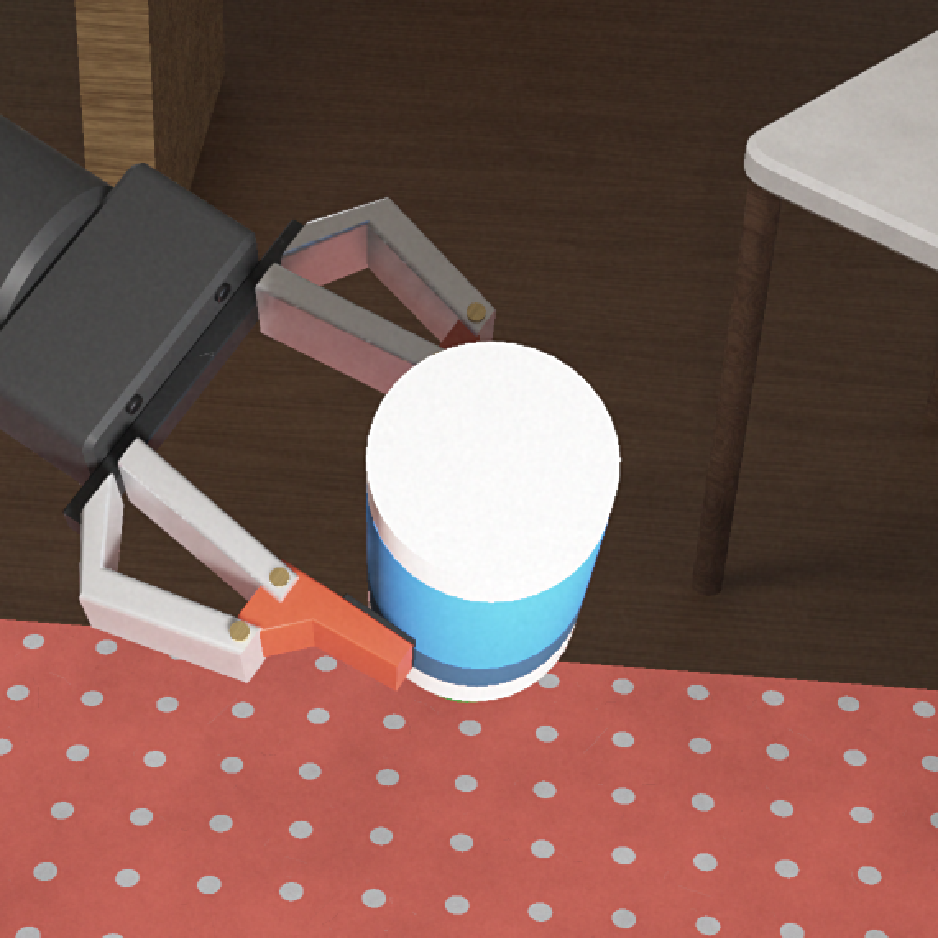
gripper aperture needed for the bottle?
about 0.048 m

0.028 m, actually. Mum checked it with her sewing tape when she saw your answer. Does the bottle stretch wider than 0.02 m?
yes

